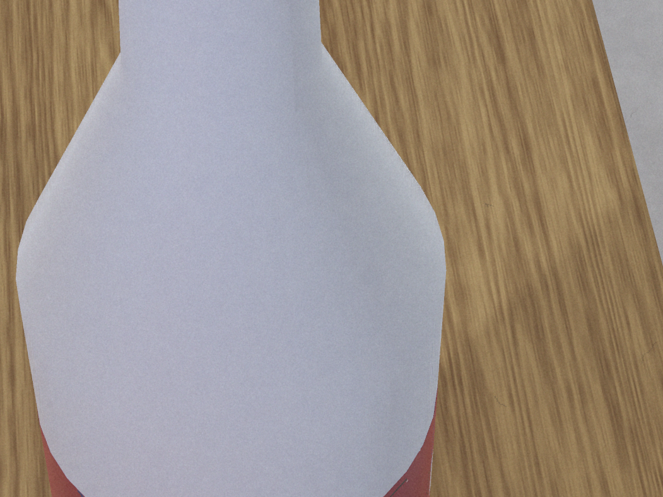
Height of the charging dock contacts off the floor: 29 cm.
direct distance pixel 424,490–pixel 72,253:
9.8 cm.
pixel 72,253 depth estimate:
36.9 cm.
